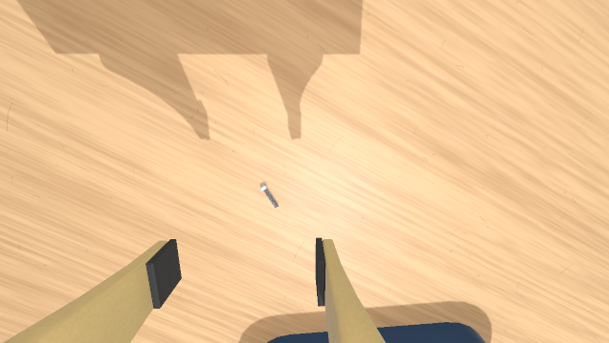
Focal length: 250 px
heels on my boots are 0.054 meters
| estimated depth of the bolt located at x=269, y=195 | 0.166 meters |
